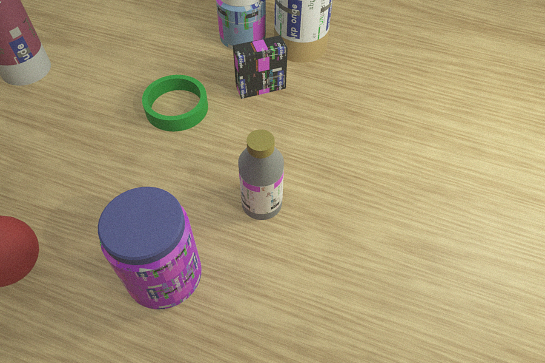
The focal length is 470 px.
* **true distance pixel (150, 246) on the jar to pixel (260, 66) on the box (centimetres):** 34.4
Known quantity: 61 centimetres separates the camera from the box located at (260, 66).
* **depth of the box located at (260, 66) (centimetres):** 61
